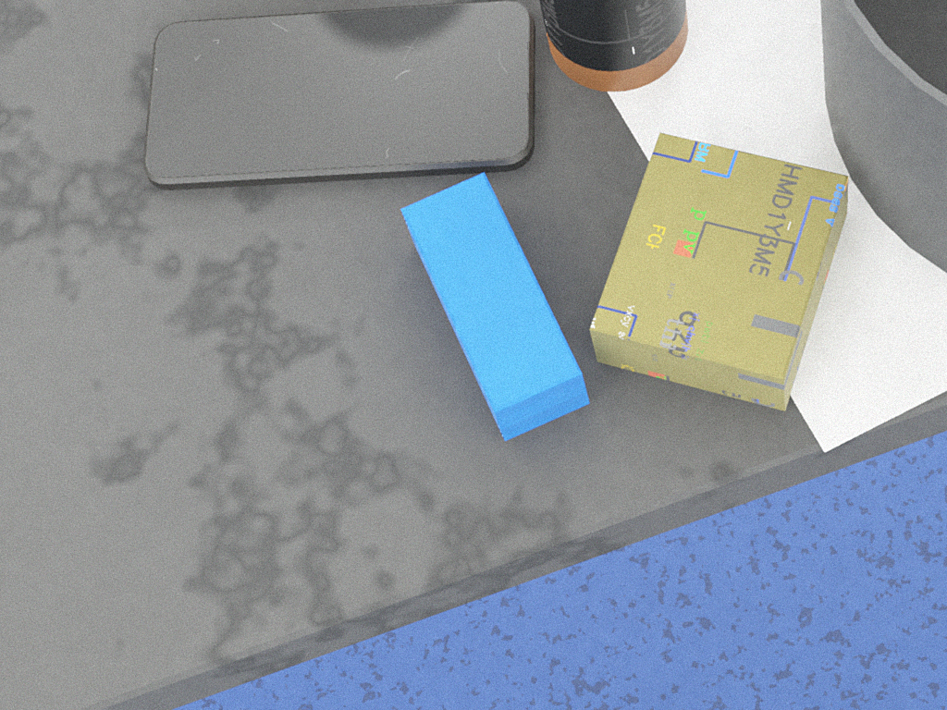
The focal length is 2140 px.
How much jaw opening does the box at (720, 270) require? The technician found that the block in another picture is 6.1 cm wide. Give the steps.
Distance from the camera ≈ 73.7 cm
Edge pixels: (622, 237), (819, 299)
Size in the image = √((819 - 622)² + (299 - 237)²) = 207 px
Physical size = distance from the camera × size in the image / focal length = 73.7 × 207 / 2140 = 7.1 cm
